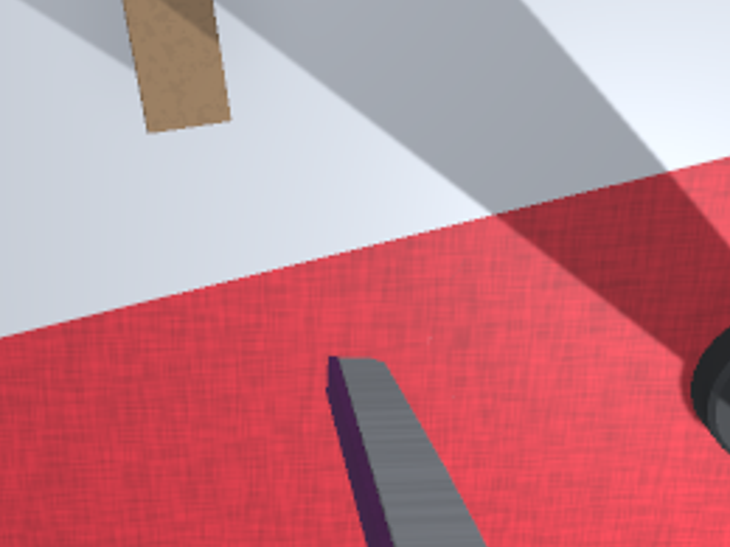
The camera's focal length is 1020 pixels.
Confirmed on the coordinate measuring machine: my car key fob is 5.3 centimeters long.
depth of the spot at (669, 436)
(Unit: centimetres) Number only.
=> 62.8
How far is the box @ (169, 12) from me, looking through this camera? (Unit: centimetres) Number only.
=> 38.7
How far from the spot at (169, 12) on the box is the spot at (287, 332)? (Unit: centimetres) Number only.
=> 21.6
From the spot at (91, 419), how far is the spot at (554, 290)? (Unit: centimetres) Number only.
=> 25.9
